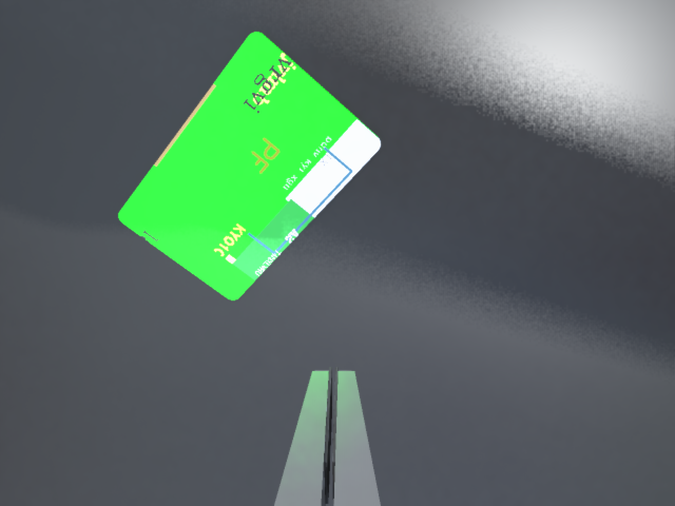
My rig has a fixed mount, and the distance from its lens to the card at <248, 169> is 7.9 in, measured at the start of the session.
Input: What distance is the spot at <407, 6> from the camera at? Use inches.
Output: 6.8
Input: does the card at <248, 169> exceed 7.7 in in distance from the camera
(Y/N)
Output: Y
